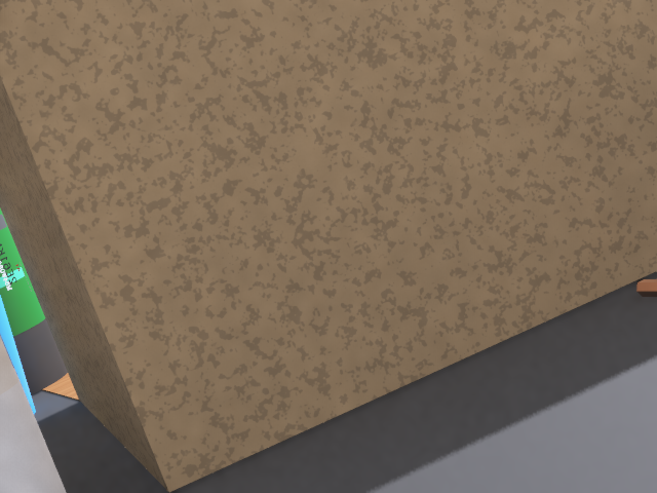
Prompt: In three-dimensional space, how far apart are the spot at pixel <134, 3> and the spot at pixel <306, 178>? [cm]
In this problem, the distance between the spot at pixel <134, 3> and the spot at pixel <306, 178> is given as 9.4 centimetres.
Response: 9.4 centimetres

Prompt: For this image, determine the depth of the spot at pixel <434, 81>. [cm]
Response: approximately 60.3 centimetres

